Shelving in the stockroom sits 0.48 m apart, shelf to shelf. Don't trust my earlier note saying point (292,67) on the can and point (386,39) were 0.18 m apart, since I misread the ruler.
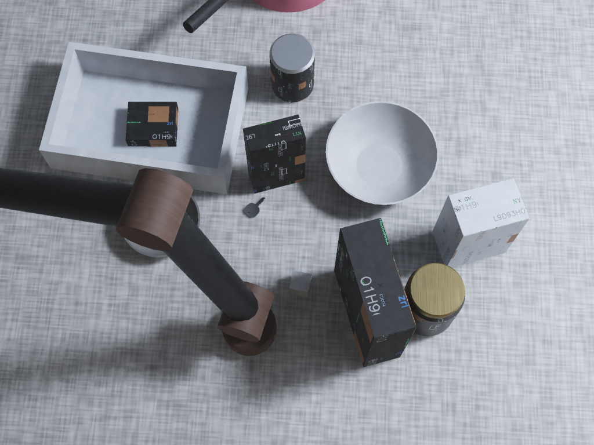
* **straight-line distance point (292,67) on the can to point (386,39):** 0.23 m
